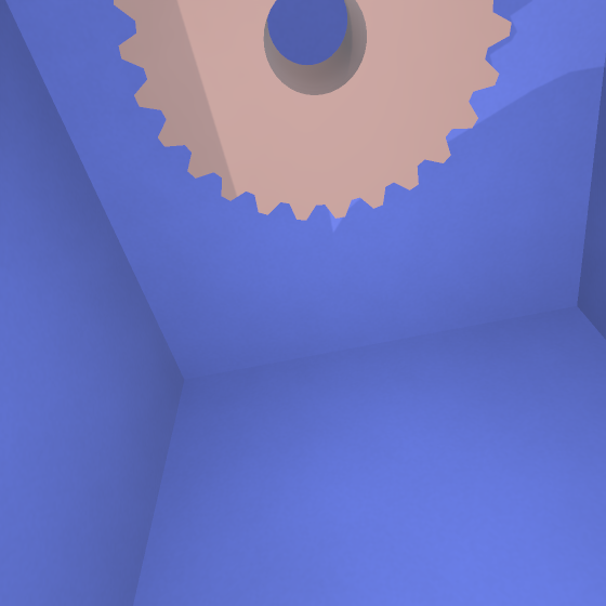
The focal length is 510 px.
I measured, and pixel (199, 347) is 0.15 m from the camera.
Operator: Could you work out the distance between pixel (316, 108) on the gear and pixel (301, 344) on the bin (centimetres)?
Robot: 7.9 centimetres
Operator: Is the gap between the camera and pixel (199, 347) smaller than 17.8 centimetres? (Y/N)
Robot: Y
